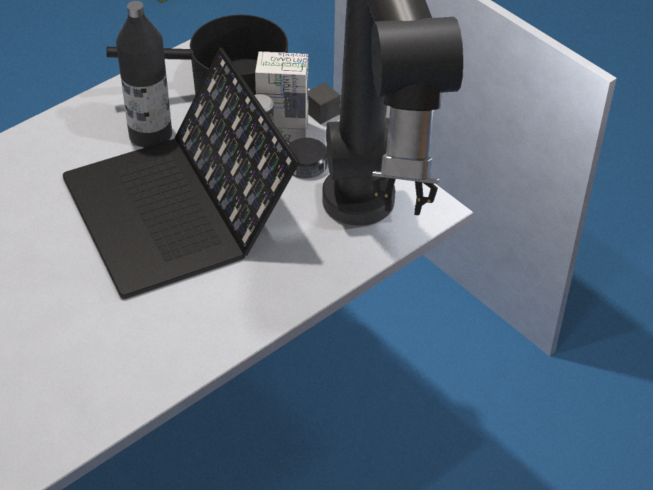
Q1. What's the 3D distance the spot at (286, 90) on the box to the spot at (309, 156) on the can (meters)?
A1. 0.13 m

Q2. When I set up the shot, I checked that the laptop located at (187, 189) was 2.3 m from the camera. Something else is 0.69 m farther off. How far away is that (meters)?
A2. 2.99 m

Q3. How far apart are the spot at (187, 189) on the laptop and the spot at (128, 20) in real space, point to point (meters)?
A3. 0.32 m

